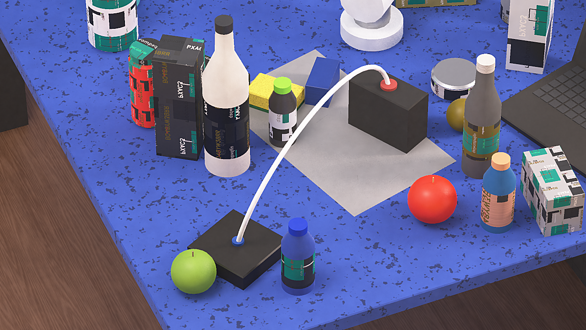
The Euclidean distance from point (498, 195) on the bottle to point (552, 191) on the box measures 0.09 metres.
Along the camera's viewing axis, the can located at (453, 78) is 4.24 metres out.
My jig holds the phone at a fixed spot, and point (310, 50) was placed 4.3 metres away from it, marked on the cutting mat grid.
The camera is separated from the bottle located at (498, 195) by 3.9 metres.
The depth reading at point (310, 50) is 4.3 metres.
